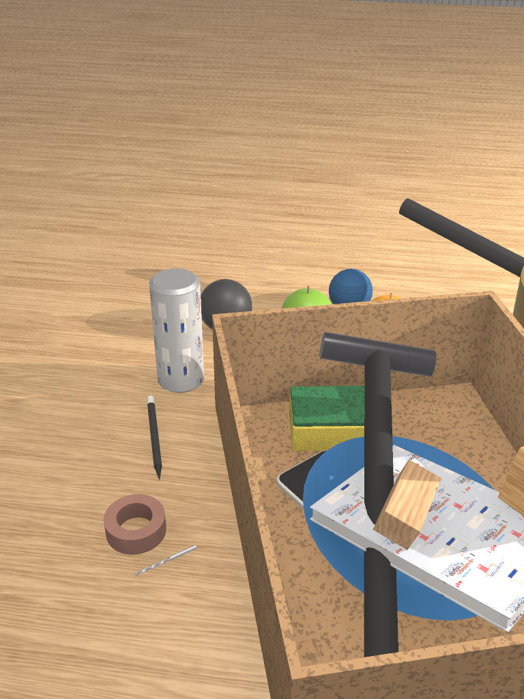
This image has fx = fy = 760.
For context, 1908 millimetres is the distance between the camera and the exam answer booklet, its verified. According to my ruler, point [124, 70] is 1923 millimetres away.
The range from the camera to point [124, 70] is 1923 millimetres.
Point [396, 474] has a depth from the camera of 660 millimetres.
